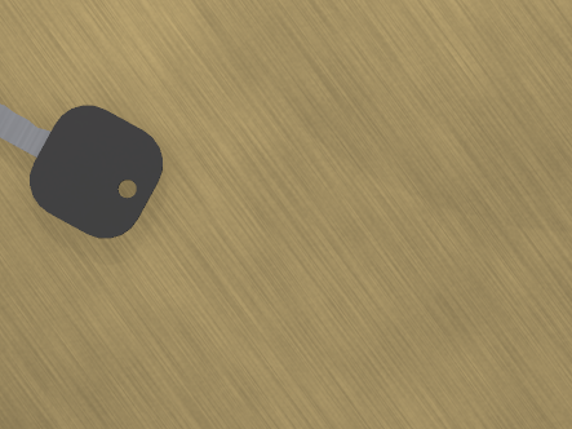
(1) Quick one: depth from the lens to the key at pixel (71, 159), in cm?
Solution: 102.9 cm
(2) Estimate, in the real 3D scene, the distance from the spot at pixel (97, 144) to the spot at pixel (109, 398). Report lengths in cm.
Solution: 5.5 cm
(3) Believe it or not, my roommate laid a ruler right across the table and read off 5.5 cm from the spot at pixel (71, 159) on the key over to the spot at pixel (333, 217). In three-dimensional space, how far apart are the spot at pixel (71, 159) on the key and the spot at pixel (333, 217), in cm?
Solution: 5.5 cm
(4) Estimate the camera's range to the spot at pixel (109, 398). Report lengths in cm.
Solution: 97.8 cm
